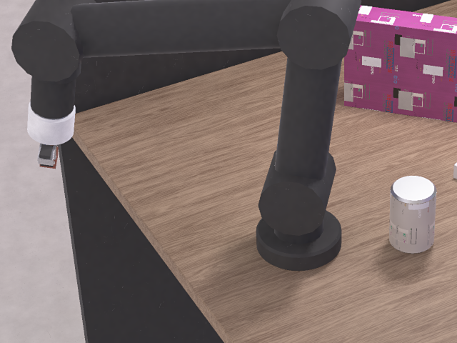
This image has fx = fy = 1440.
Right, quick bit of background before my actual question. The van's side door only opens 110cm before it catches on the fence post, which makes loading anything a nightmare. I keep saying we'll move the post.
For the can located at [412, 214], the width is 7cm.
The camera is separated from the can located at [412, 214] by 230cm.
